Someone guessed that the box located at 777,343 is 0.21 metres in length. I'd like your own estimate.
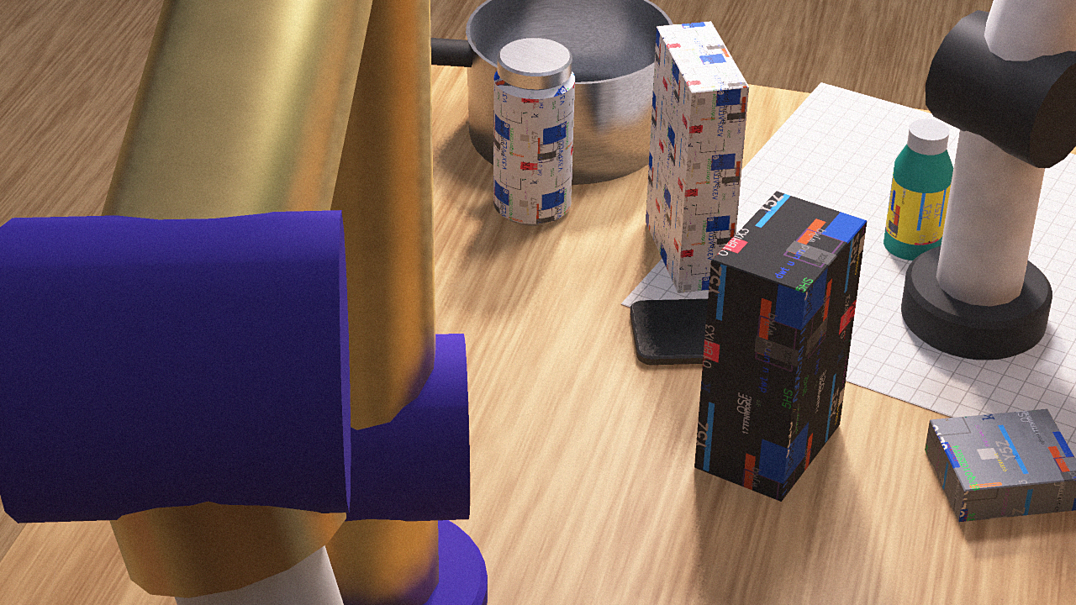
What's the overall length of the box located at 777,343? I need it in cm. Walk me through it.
Distance from the camera ≈ 136.1 cm
Opposite edges: (755, 491), (795, 197)
Size in the image = √((795 − 755)² + (491 − 197)²) = 297 px
Focal length ≈ 2080 px
True size = distance from the camera × size in the image ÷ focal length = 136.1 × 297 ÷ 2080 = 19.4 cm
